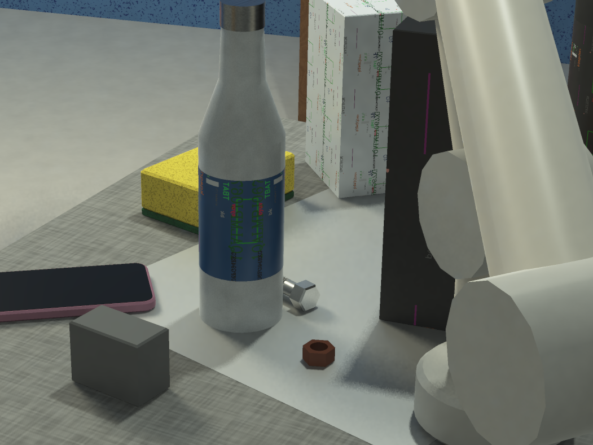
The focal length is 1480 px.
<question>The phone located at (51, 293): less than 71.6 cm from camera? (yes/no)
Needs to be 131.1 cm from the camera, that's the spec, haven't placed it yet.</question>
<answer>no</answer>
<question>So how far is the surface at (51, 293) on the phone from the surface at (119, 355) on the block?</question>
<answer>about 15.3 cm</answer>
